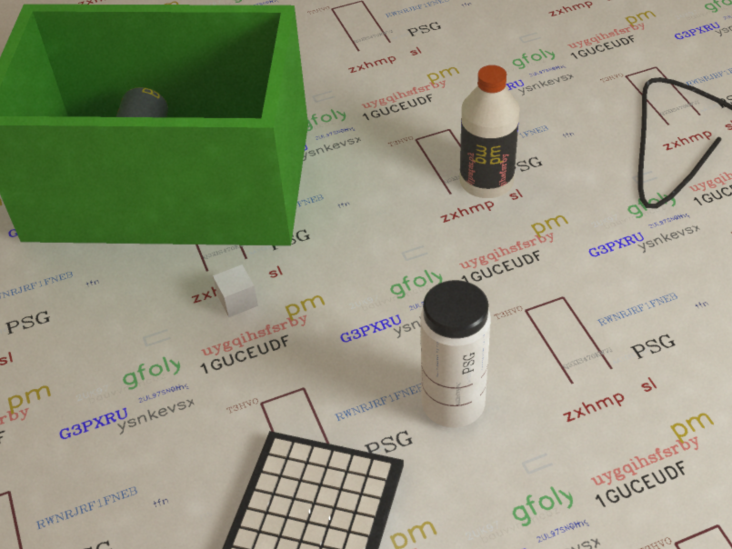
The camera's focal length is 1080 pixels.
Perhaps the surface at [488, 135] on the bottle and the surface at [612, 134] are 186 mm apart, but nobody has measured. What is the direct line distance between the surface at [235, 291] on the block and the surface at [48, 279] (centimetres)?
21.8cm
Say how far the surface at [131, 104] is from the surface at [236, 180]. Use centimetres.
18.7cm
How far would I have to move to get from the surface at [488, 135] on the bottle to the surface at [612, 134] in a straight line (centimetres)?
21cm
